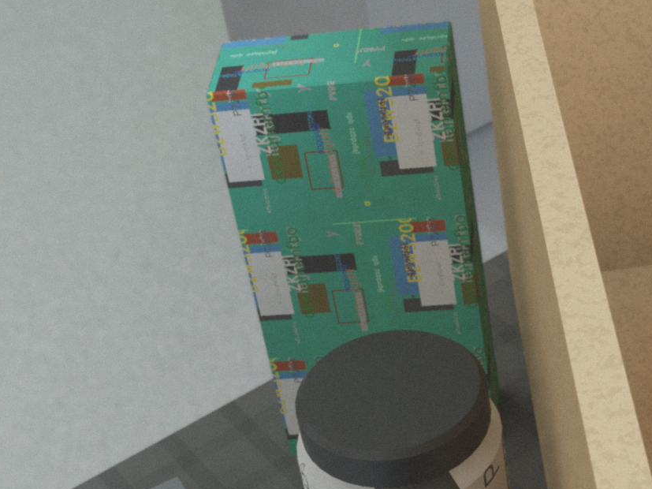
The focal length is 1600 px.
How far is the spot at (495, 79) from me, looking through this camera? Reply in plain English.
Roughly 561 millimetres.
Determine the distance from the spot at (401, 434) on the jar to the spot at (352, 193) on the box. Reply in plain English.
About 127 millimetres, straight-line.
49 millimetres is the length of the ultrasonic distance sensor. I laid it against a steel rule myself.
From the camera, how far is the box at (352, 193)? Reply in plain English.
Roughly 567 millimetres.
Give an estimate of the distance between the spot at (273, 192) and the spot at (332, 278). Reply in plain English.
approx 43 millimetres
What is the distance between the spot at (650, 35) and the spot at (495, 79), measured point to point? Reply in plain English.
Somewhere around 108 millimetres.
